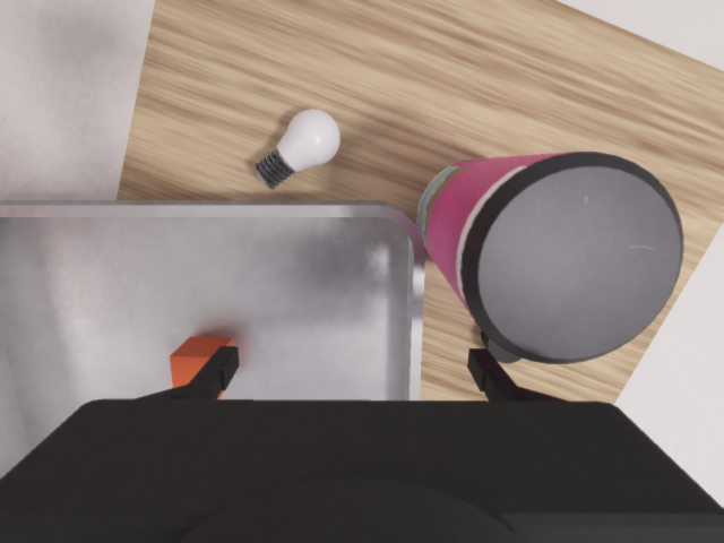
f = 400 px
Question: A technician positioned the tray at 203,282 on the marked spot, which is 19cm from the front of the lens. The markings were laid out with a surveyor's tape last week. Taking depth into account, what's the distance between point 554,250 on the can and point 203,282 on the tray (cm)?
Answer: approx. 15.7cm

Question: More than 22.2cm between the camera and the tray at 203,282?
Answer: nope

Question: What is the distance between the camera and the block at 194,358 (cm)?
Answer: approx. 17.7cm

